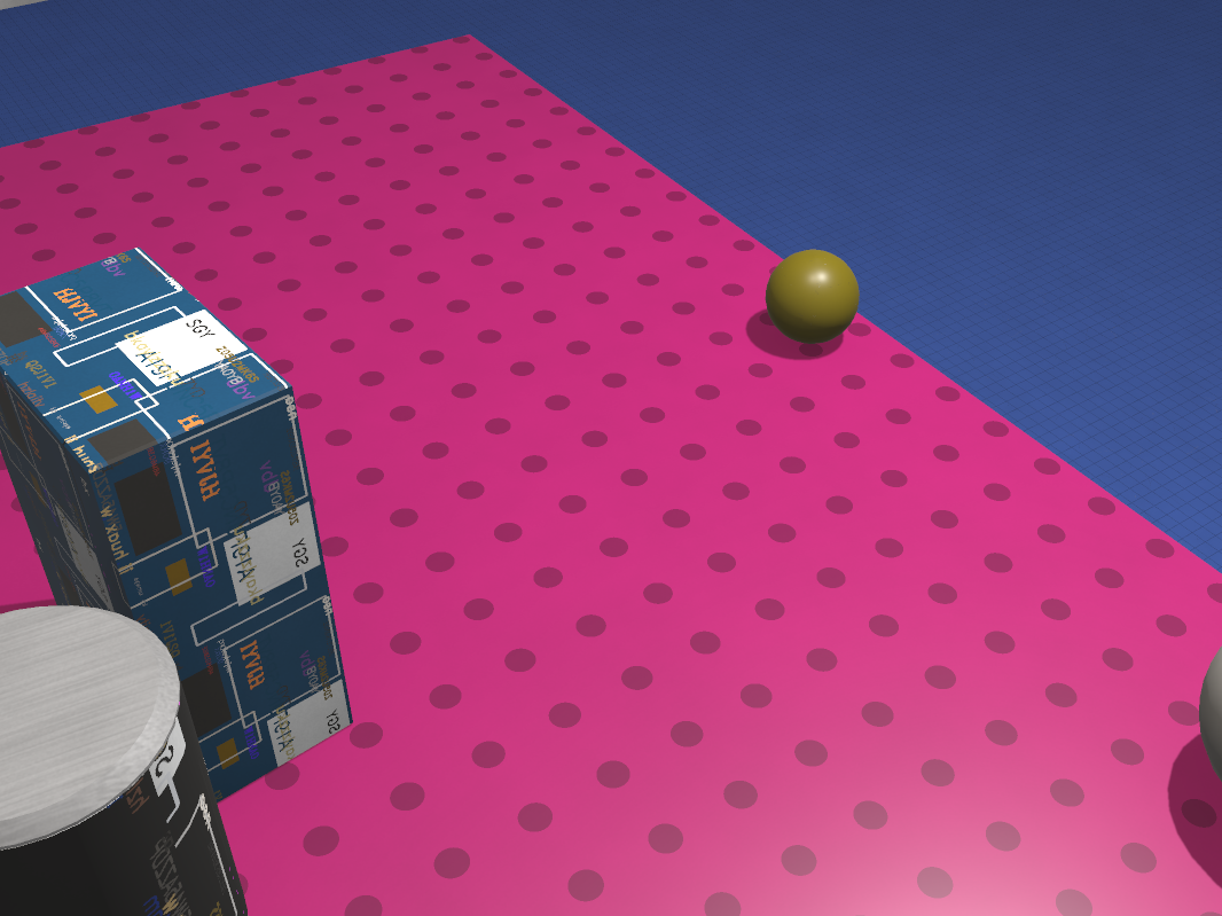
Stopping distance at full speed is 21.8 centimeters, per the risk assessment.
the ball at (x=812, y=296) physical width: 4.1 centimeters
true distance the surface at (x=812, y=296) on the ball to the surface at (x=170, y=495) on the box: 32.6 centimeters
